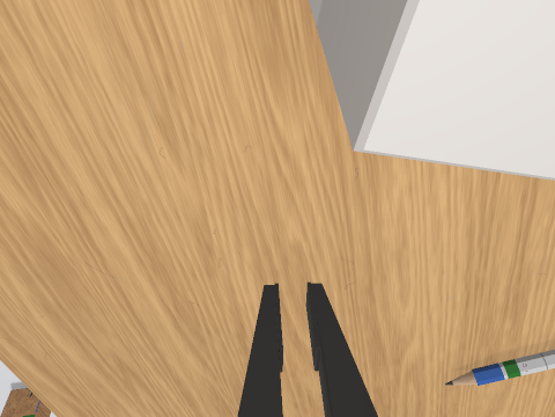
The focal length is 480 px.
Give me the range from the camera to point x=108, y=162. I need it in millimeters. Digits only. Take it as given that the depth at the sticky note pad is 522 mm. 150
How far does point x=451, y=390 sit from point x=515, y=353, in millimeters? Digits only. 39
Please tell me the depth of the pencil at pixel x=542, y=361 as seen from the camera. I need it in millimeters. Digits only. 223
